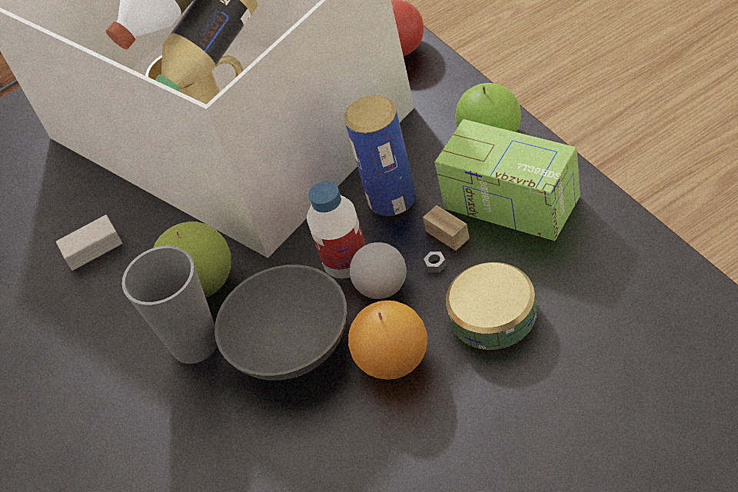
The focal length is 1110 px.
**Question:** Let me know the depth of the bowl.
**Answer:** The bowl is at a depth of 1.124 metres.

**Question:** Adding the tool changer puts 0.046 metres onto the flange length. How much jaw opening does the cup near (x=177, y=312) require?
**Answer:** Width-wise, the cup near (x=177, y=312) comes in at 0.062 metres.

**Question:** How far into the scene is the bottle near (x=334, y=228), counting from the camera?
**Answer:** The z-distance from the camera to the bottle near (x=334, y=228) is 1.094 metres.

